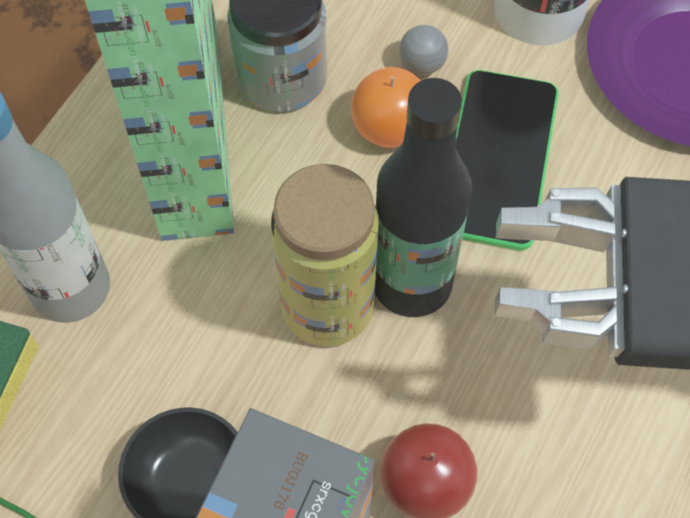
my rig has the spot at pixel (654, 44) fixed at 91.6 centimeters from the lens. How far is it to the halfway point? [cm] 45.8 centimeters
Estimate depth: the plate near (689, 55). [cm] 91.1 centimeters
